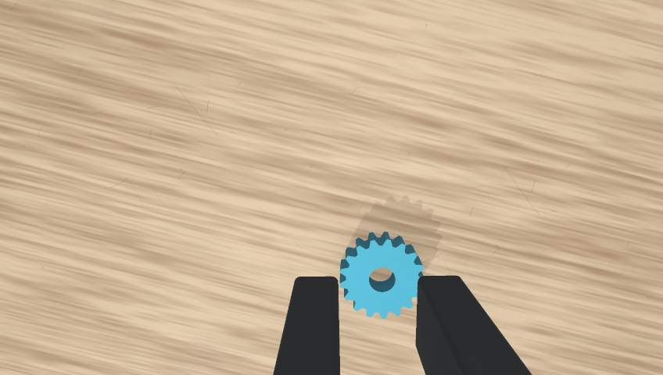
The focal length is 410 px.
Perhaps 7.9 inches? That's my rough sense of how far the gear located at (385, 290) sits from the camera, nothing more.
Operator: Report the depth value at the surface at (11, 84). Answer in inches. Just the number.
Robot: 7.8
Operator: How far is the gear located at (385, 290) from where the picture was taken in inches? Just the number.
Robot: 8
